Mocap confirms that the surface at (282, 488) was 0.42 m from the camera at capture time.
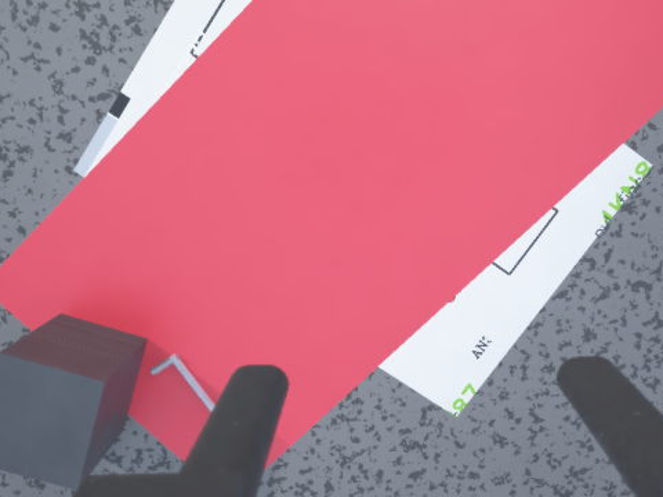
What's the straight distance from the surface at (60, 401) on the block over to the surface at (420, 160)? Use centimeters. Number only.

25

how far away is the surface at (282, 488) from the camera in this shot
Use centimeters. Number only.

42

